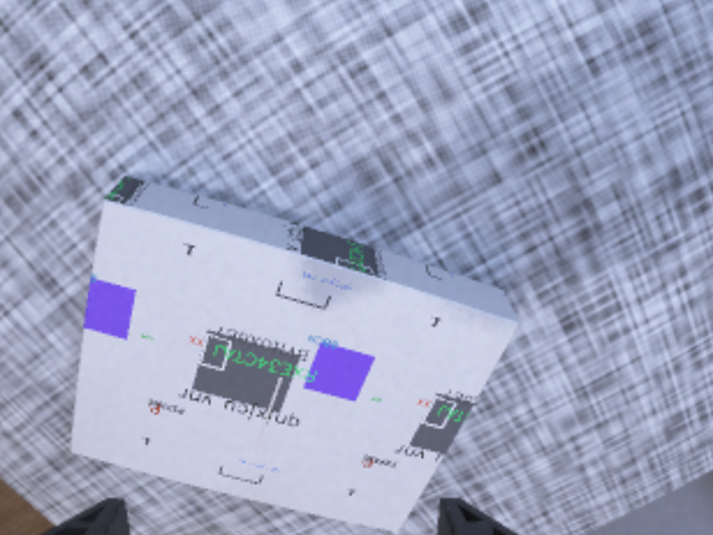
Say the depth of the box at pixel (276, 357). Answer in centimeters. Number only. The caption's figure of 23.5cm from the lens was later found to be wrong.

26.8

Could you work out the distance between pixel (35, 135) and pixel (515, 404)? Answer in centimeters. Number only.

26.5

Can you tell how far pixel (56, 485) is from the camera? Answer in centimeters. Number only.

33.8

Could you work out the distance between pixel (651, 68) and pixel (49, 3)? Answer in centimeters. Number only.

24.9

